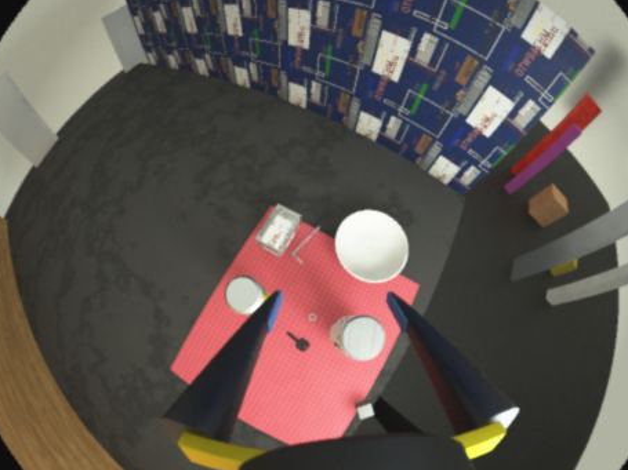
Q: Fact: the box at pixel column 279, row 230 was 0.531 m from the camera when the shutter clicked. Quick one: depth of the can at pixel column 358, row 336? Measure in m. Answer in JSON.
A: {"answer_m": 0.364}
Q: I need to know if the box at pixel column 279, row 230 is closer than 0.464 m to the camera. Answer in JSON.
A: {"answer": false}
